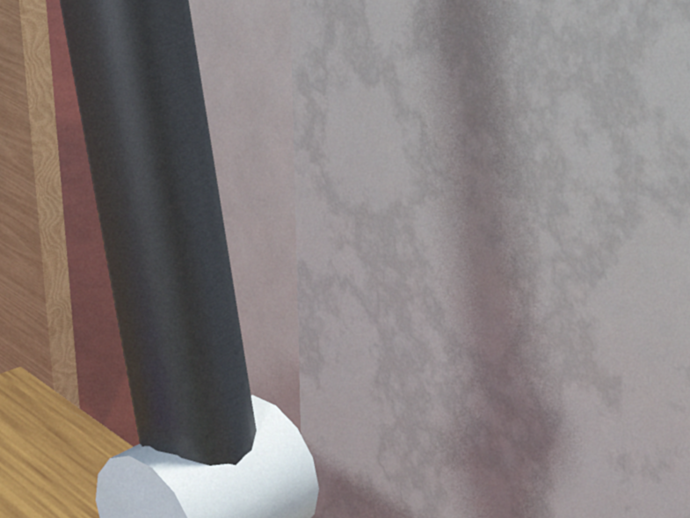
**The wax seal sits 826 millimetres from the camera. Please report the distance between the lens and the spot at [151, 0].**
581 millimetres

